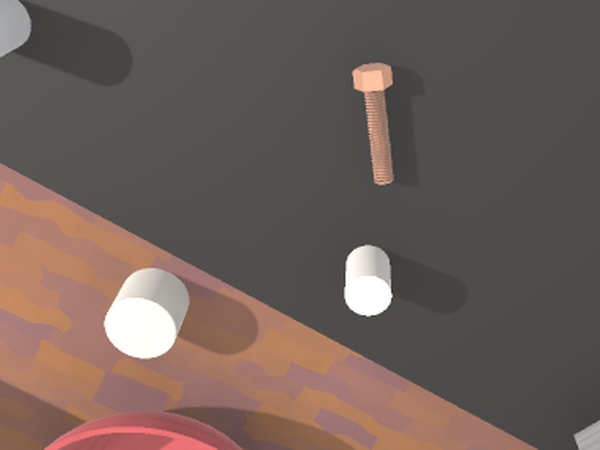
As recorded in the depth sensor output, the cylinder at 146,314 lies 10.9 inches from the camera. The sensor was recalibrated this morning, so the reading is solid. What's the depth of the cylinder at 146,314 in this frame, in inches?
Depth: 10.9 inches.

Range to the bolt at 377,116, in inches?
Depth: 9.8 inches.

